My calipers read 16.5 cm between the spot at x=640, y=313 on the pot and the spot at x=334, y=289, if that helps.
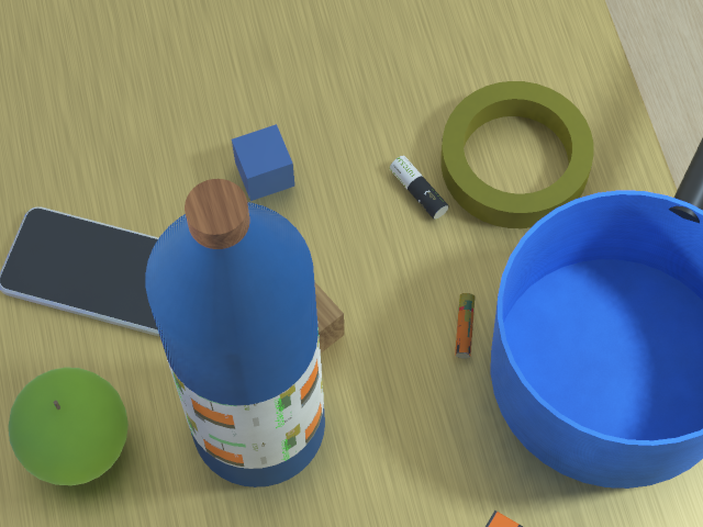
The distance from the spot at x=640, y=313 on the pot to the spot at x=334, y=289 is 16.5 cm.
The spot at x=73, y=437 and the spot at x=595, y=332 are 27.9 cm apart.
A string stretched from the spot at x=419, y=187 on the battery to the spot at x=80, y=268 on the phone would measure 19 cm.
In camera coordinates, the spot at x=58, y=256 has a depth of 83.3 cm.
